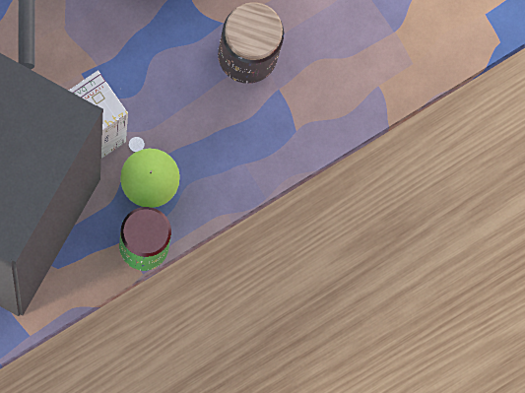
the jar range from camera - 3.78 meters
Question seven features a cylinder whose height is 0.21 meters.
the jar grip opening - 0.08 meters
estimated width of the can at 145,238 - 0.06 meters
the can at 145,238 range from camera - 3.76 meters
